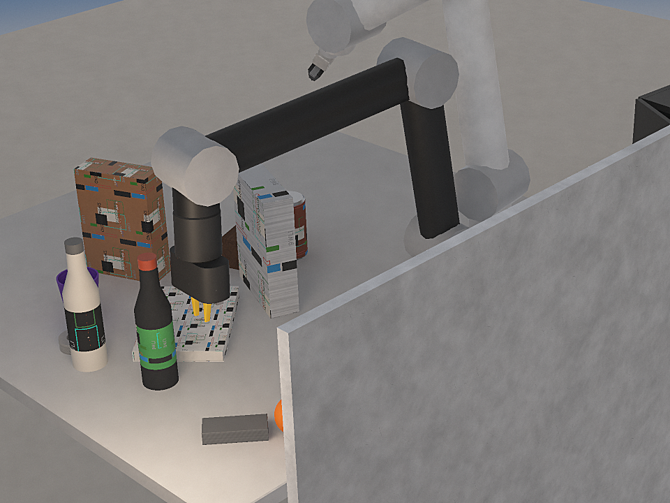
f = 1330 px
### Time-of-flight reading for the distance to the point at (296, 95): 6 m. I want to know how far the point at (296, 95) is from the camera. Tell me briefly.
The depth is 6 m.

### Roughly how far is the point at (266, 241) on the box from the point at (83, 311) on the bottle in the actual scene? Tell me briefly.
It comes to 0.34 m.

